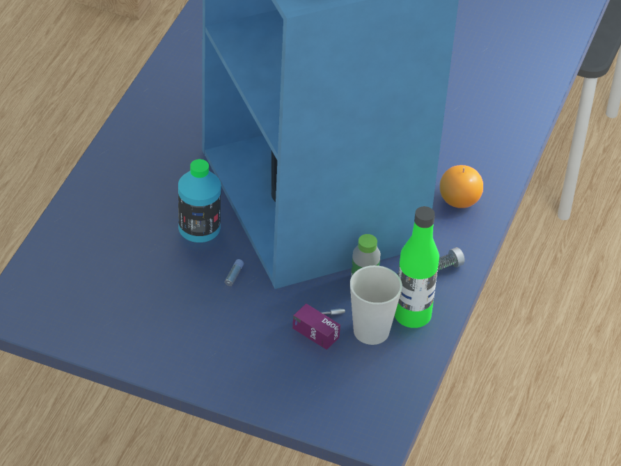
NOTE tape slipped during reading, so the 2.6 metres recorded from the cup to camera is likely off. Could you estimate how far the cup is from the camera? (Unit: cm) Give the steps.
Actual size ≈ 7.0 cm
Endpoints: (351, 305), (397, 305)
Apparent size = 397 - 351 = 46 px
Focal length ≈ 1910 px
Depth = focal length × actual size / apparent size = 1910 × 7.0 / 46 = 290.7 cm
